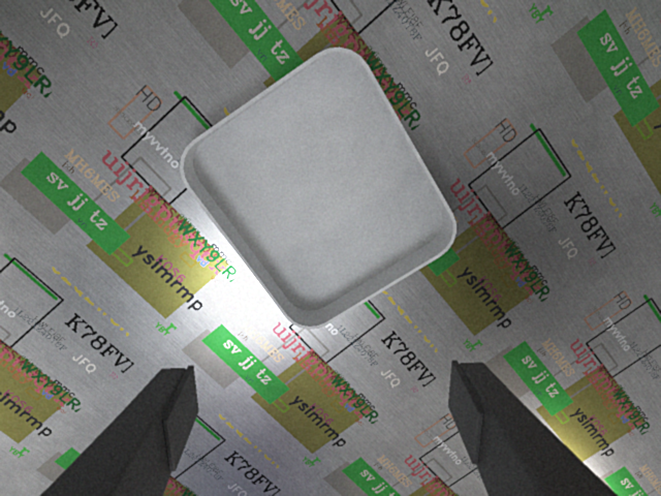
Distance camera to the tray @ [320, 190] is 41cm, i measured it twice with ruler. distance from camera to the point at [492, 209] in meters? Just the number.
0.427

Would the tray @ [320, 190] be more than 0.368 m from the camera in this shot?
Yep.

